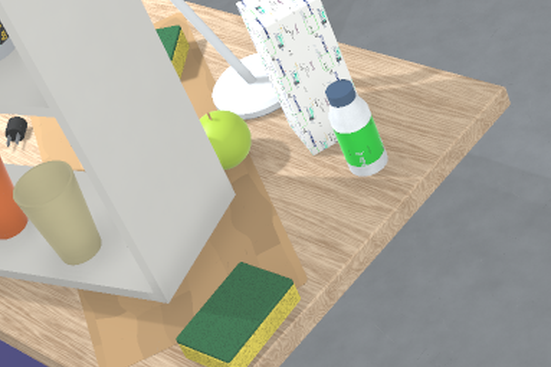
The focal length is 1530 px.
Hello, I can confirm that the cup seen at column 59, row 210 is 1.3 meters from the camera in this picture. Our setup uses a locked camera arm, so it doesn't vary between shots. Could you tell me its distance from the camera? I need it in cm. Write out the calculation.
Distance ~ 130.0 cm (from the question)
So the depth is 130.0 cm.
